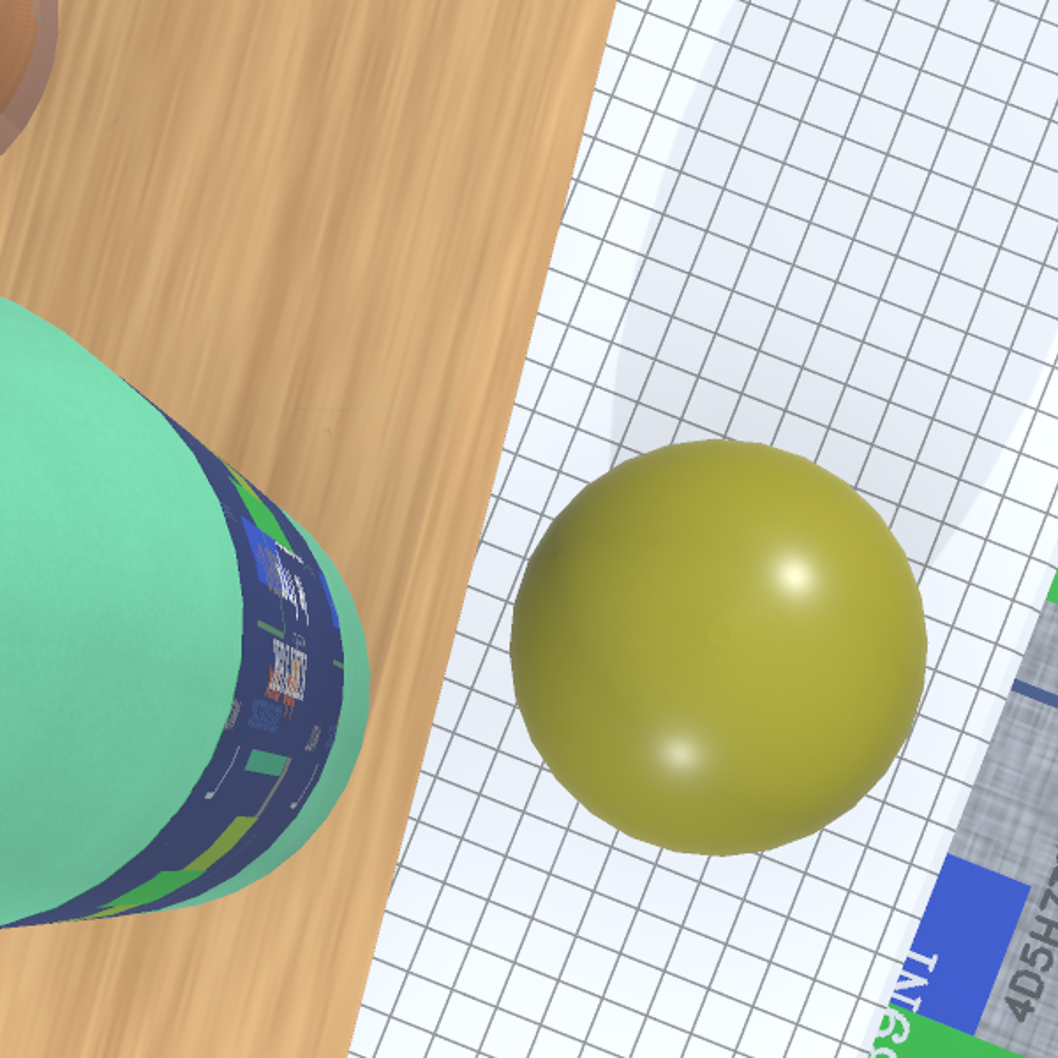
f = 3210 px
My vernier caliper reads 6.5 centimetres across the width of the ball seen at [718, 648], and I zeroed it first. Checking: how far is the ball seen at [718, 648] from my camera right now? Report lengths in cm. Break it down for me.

Physical span = 6.5 cm (from the question)
Opposite edges: (521, 581), (916, 713)
Apparent span = sqrt((916 - 521)**2 + (713 - 581)**2) = 416 px
Distance from the camera = focal length * physical span / apparent span = 3210 * 6.5 / 416 = 50.2 cm
